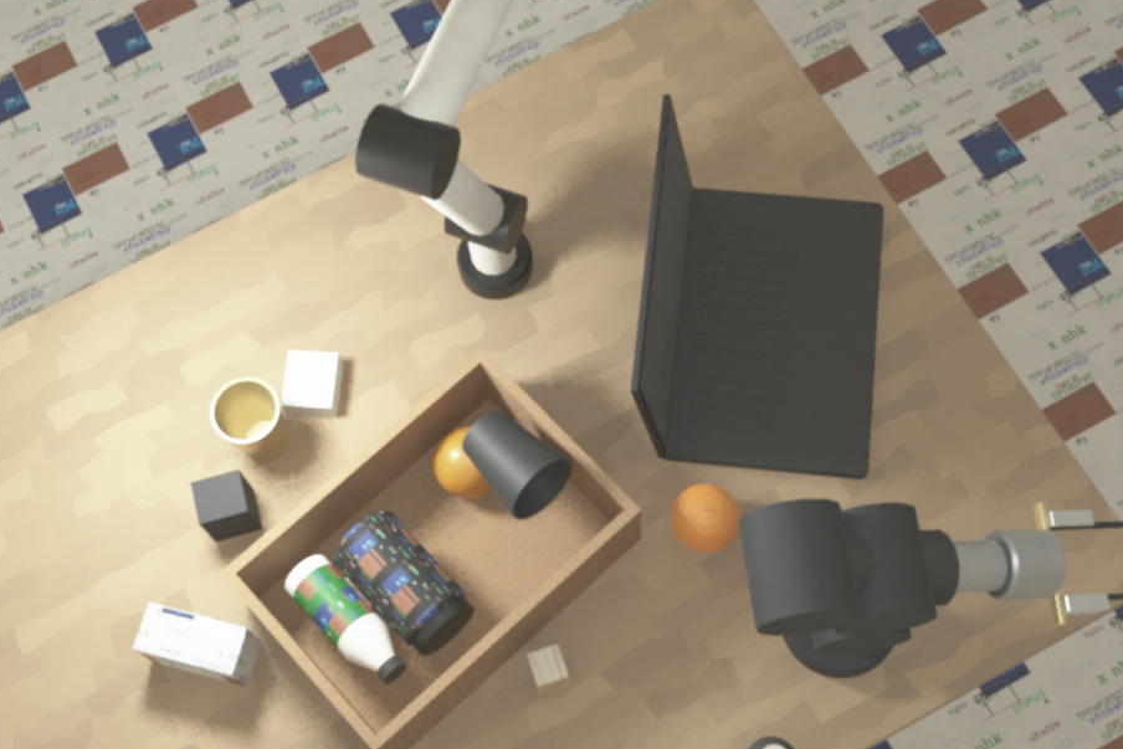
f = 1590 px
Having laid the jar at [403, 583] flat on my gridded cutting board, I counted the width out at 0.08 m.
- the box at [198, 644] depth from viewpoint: 1.69 m
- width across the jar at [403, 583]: 0.08 m
